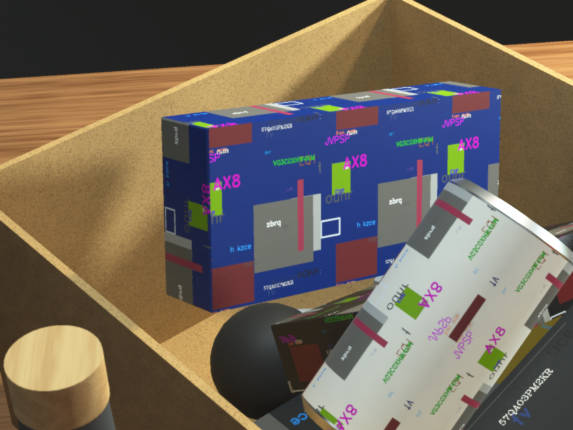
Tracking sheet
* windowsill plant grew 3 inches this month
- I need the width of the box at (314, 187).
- Maybe 4 inches.
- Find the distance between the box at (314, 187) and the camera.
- The box at (314, 187) sits about 28 inches away.
